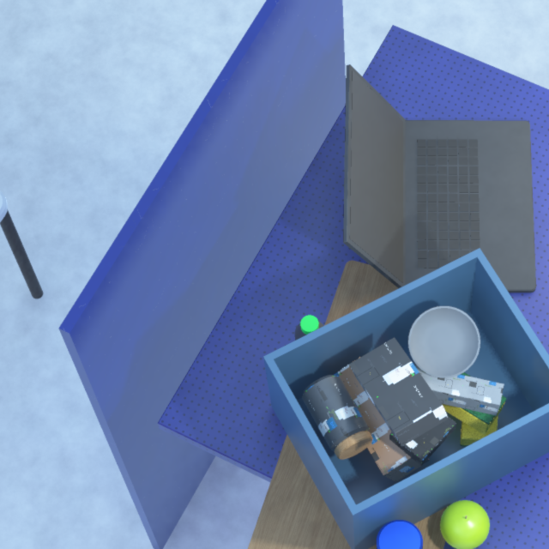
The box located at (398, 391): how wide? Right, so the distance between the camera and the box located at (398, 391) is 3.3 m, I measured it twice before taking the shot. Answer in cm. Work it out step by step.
Depth ≈ 330.0 cm (from the question)
Edges: (376, 406), (421, 376)
Size in pixels = sqrt((421 - 376)^2 + (406 - 376)^2) = 54 px
Focal length ≈ 1690 px
True size = depth * size in pixels / focal length = 330.0 * 54 / 1690 = 10.5 cm
